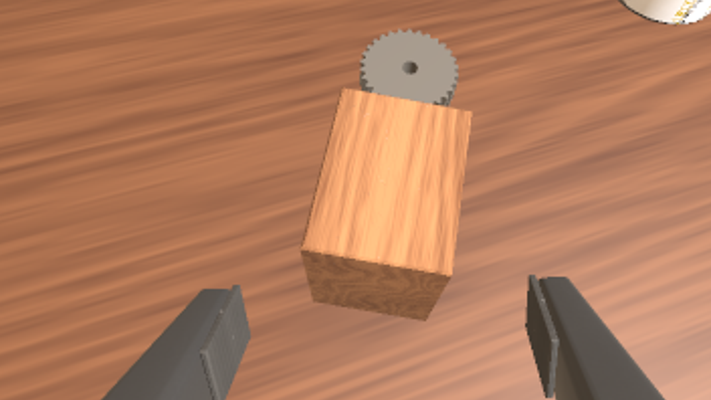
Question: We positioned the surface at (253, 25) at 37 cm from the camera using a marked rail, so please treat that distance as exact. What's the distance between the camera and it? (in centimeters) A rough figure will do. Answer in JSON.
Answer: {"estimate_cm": 37}

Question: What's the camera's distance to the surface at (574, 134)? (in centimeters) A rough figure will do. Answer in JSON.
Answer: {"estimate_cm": 34}

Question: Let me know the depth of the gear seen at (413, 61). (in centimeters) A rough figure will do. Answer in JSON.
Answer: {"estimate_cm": 34}

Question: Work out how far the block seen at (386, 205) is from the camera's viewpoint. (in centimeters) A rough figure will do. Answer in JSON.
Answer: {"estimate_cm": 22}

